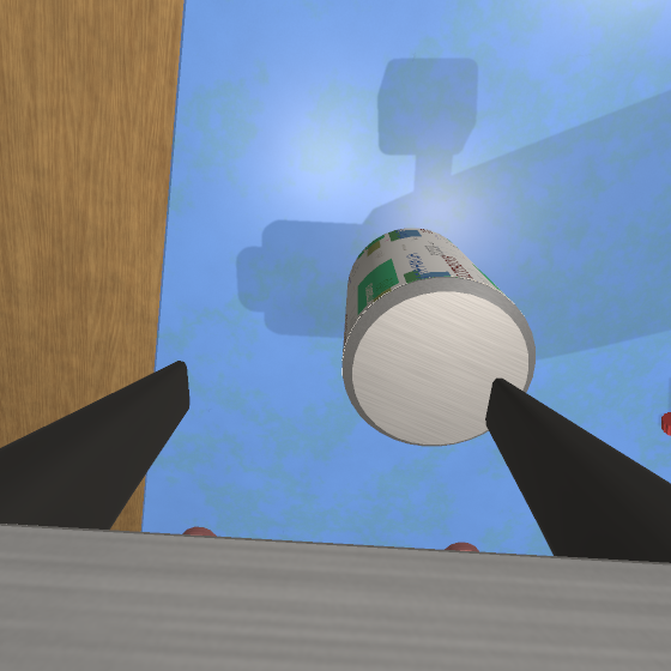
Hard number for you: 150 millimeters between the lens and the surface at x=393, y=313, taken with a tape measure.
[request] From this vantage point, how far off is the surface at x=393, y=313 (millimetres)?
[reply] 150 millimeters
